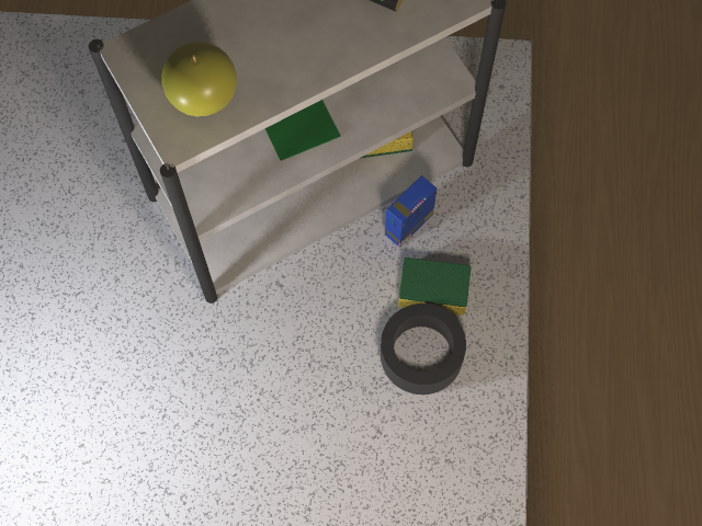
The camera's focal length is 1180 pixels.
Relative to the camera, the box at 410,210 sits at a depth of 1.5 metres.
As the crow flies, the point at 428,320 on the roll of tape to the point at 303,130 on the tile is 0.3 metres.
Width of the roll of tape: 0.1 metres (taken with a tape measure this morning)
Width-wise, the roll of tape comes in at 0.1 metres.
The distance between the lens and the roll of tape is 1.4 metres.
